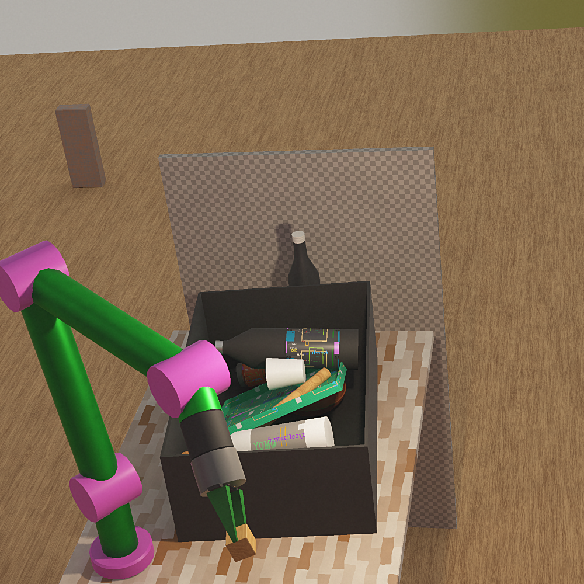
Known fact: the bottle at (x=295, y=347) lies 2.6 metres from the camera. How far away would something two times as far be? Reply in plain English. That would be 5.2 metres.
